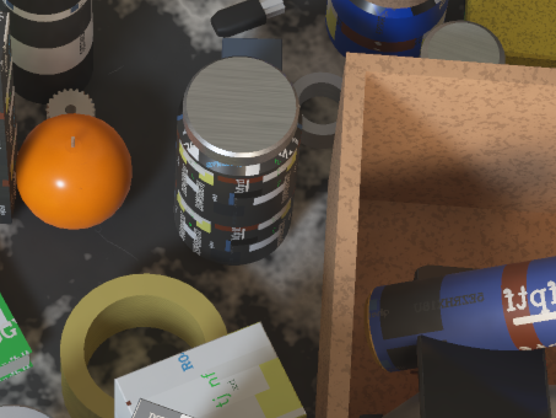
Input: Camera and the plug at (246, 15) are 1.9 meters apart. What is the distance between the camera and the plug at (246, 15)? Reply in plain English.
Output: Measured from the camera, the plug at (246, 15) is 1.9 meters away.
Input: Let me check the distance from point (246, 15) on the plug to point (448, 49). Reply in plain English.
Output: The direct distance between point (246, 15) on the plug and point (448, 49) works out to 0.2 meters.
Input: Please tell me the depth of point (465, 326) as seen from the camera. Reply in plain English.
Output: The distance from the camera to point (465, 326) is 1.7 meters.
